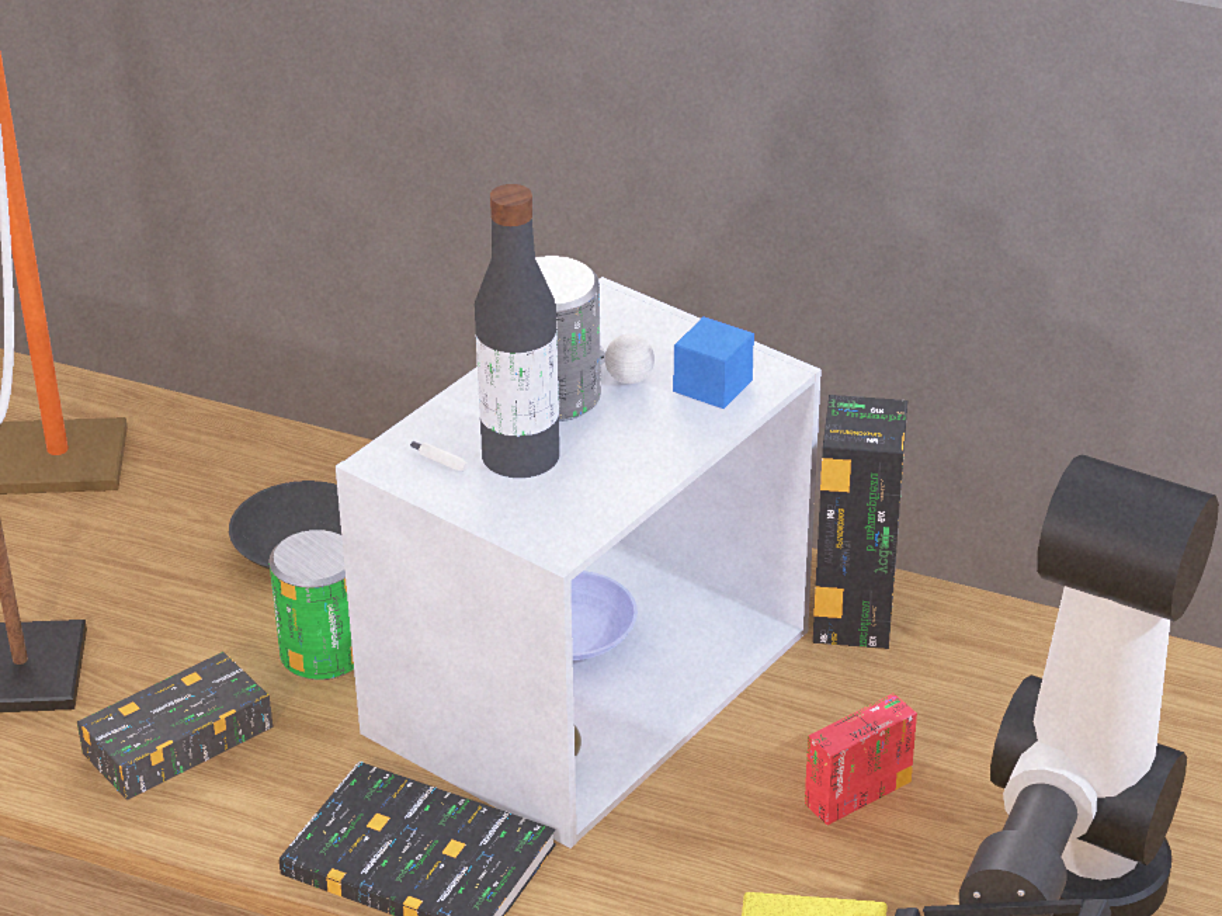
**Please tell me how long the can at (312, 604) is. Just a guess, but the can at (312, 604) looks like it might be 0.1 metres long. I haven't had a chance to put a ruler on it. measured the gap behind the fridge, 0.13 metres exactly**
0.13 metres

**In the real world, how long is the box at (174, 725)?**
0.15 metres

